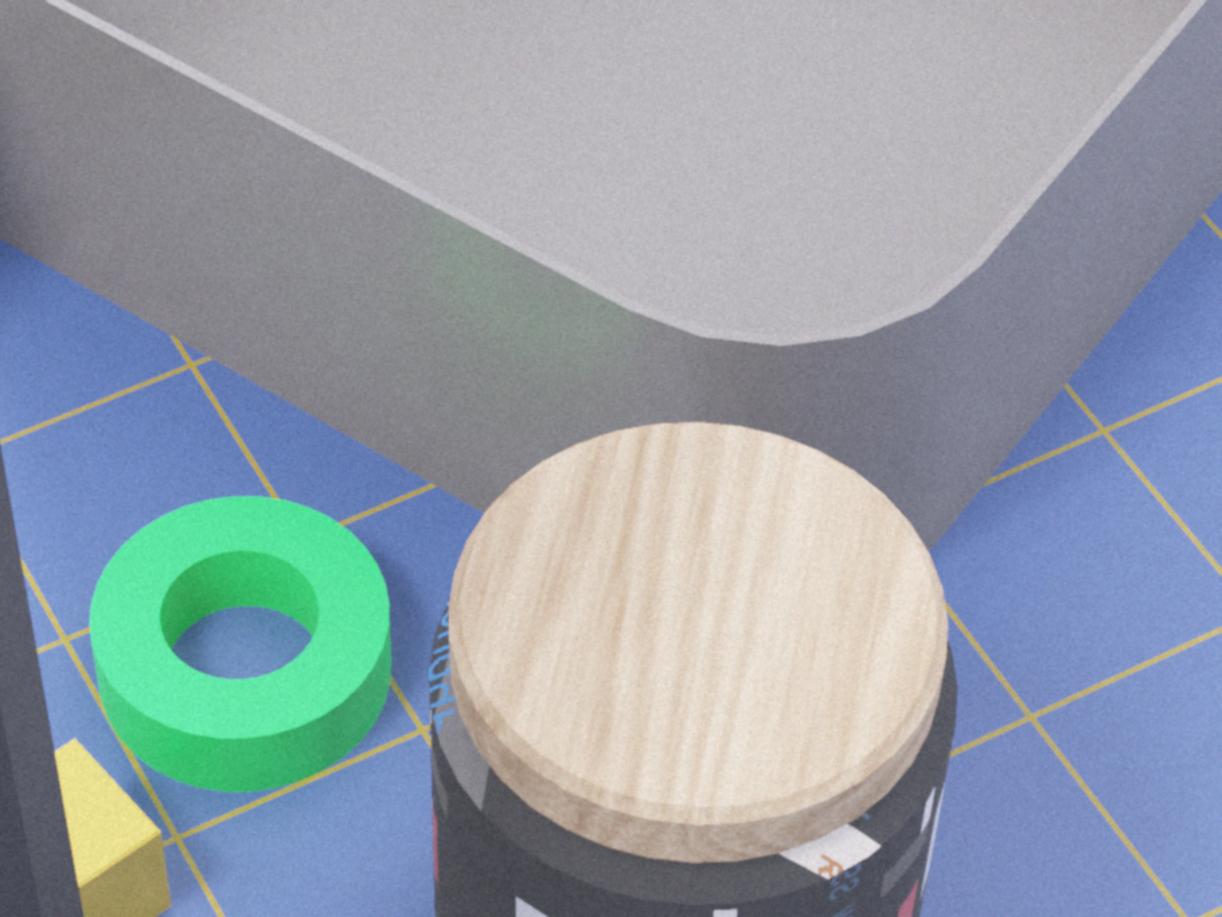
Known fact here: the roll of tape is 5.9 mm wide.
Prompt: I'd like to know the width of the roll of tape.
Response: Roughly 5.9 cm. The 5.9 mm figure must have the wrong number or unit.

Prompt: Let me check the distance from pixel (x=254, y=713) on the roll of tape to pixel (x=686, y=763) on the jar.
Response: ~15.4 cm

